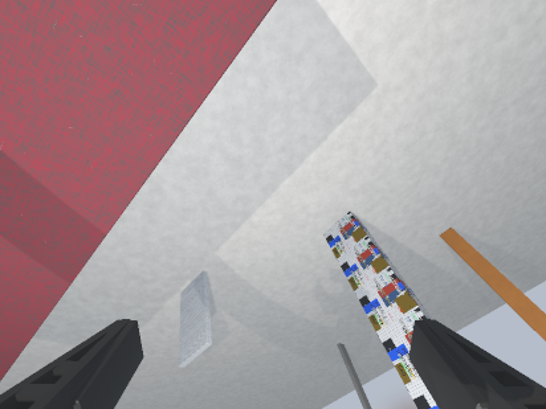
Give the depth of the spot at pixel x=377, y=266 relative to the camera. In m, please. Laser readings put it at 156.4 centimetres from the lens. 1.564 m.
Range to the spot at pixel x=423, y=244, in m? 2.318 m.
